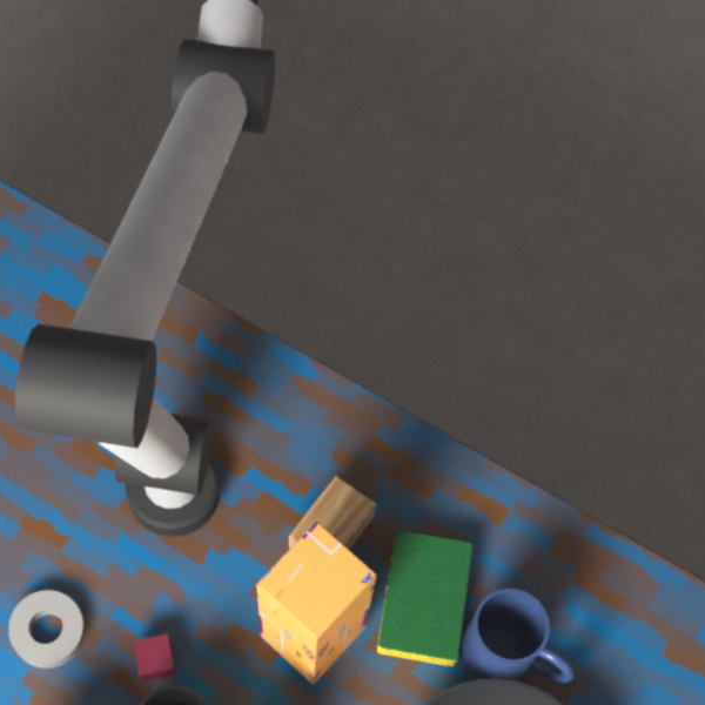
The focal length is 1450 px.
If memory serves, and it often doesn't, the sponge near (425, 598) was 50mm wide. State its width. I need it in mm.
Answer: 74
